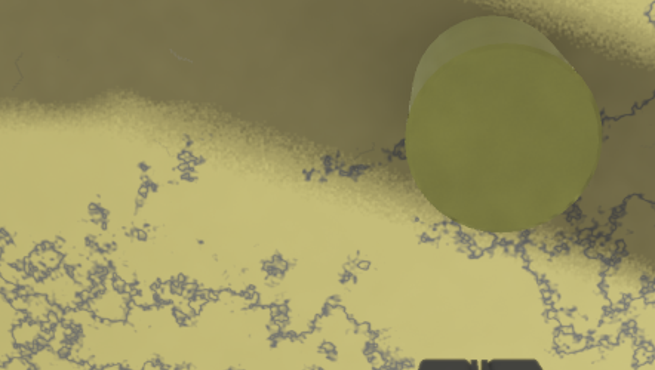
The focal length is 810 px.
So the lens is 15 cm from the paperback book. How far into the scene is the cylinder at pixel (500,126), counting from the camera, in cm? Roughly 21 cm.
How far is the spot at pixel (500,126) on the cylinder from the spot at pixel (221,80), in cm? Roughly 11 cm.
